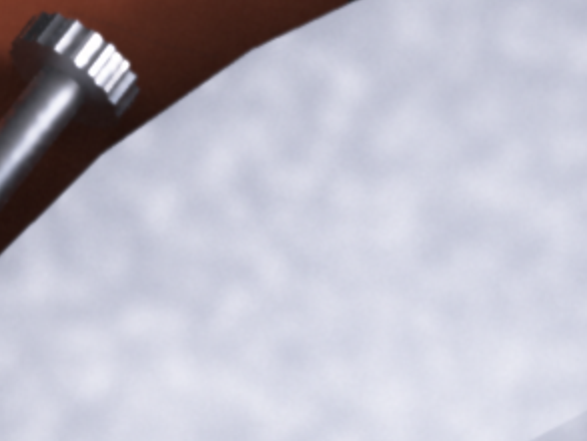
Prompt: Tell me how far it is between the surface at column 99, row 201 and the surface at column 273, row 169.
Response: 1.8 centimetres.

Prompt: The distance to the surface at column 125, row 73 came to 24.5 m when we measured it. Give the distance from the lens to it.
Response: I think there's been a mix-up: it looks like 24.5 centimetres, not 24.5 m.

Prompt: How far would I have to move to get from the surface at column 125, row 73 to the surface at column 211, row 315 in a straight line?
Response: 3.1 centimetres.

